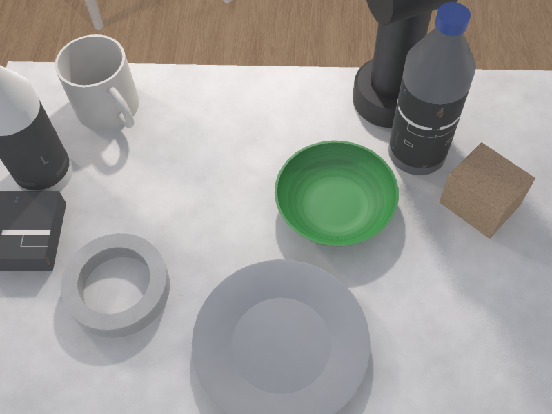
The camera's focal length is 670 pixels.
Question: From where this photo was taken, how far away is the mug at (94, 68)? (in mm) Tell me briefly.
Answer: Depth: 843 millimeters.

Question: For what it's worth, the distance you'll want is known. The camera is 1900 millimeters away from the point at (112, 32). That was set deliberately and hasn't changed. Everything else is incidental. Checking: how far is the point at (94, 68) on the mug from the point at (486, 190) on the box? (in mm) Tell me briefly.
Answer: 493 millimeters

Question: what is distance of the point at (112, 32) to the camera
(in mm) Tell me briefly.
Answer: It's 1900 millimeters, as stated.

